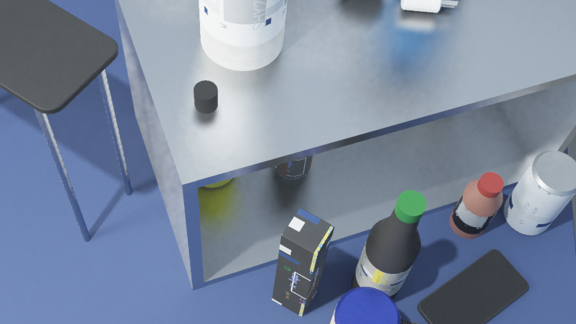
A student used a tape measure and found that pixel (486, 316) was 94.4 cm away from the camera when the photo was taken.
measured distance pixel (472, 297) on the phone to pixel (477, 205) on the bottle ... 12 cm.
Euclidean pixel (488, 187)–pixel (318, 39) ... 28.9 cm.
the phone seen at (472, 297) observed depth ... 95.6 cm.
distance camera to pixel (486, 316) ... 94.4 cm.
